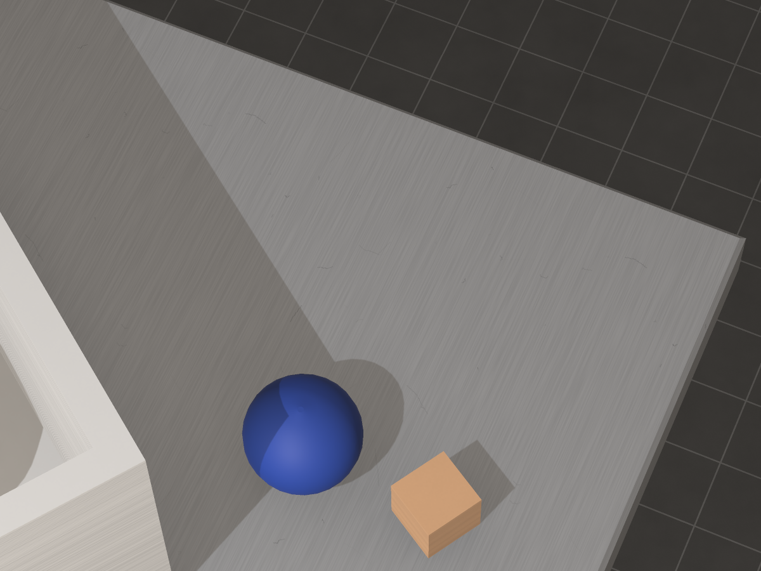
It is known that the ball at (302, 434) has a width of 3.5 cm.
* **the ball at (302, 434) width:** 3.5 cm
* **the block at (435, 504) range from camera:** 76.4 cm
